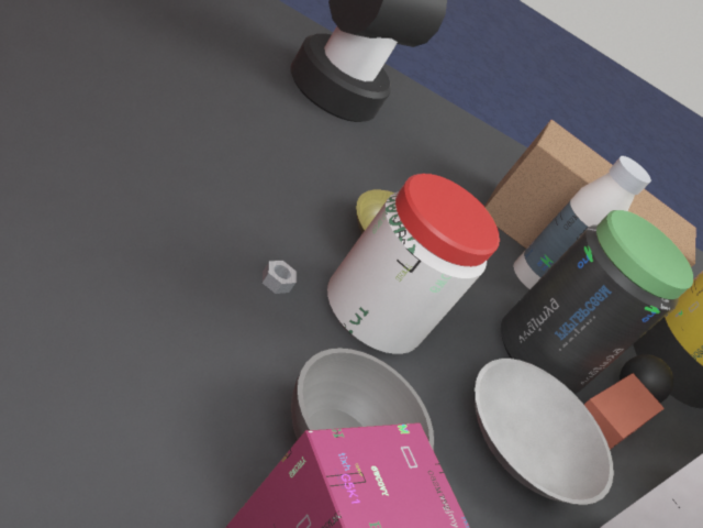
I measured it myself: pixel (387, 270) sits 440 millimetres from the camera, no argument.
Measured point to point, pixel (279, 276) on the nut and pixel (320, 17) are 2433 millimetres apart.
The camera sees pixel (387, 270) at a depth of 440 millimetres.
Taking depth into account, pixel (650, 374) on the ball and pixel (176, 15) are 452 millimetres apart.
